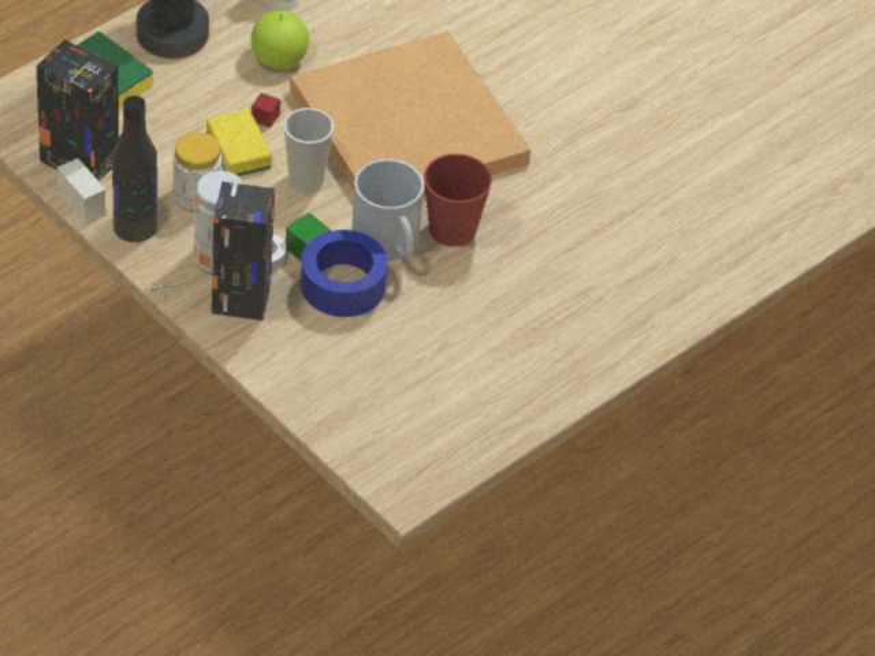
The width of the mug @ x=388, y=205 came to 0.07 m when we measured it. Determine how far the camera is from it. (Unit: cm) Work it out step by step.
Actual span = 7.0 cm (your figure)
Edge pixels: (353, 207), (419, 211)
Apparent span = sqrt((419 - 353)^2 + (211 - 207)^2) = 66 px
Focal length: about 3160 px
Depth = focal length * actual span / apparent span = 3160 * 7.0 / 66 = 335.2 cm
